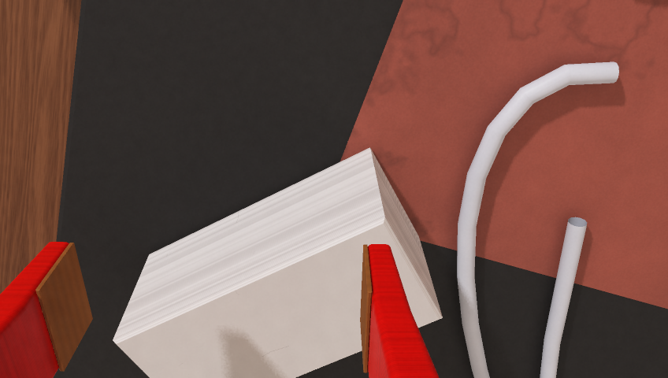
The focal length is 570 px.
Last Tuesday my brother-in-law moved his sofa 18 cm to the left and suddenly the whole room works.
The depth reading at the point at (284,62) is 18 cm.
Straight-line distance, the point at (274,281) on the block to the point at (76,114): 8.8 cm.
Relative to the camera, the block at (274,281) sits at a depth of 16.3 cm.
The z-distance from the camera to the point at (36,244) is 108.1 cm.
